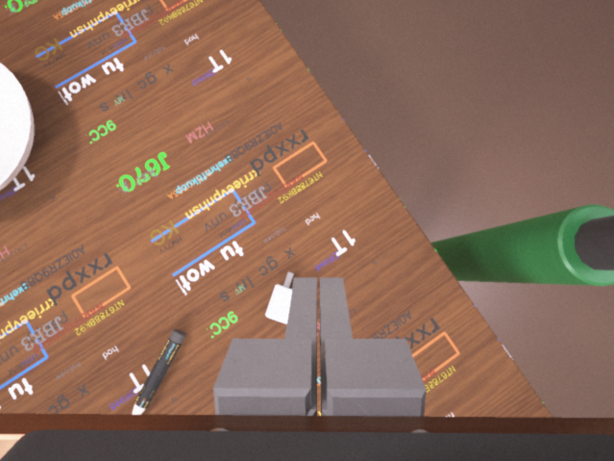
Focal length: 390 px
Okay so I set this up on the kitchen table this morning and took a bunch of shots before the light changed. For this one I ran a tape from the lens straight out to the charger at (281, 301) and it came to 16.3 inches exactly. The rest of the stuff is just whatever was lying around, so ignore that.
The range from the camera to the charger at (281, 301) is 16.3 inches.
